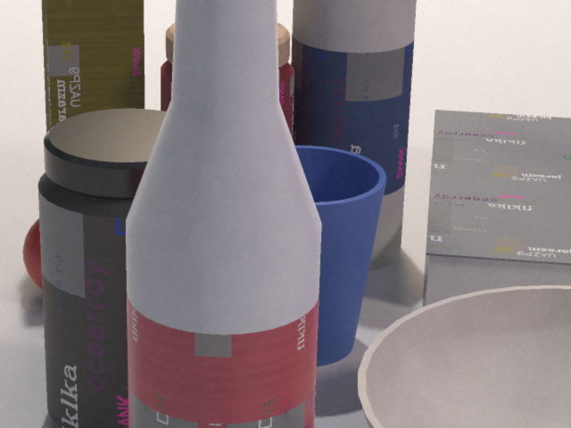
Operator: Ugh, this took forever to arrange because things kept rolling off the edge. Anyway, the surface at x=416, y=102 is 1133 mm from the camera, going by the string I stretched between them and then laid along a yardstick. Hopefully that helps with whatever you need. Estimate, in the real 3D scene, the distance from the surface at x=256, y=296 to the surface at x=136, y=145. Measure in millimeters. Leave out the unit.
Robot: 160
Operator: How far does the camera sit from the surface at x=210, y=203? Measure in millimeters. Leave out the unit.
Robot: 485
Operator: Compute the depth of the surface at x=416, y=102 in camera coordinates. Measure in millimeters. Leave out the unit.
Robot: 1133
